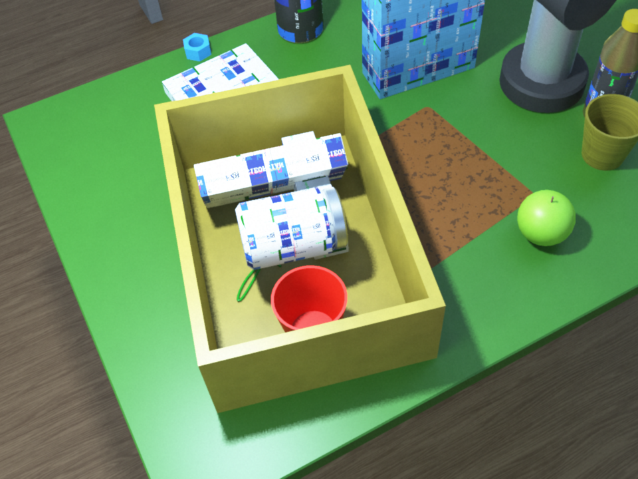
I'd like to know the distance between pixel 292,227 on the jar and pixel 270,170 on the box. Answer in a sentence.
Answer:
Taking depth into account, pixel 292,227 on the jar and pixel 270,170 on the box are 12.1 centimetres apart.
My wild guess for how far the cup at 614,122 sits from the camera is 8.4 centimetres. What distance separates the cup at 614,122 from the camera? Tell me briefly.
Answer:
The cup at 614,122 is at a depth of 104.1 centimetres.
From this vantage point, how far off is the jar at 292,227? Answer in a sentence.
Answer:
The z-distance from the camera to the jar at 292,227 is 86.4 centimetres.
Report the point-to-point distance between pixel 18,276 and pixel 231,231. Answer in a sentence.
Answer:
A string stretched from pixel 18,276 to pixel 231,231 would measure 118.6 centimetres.
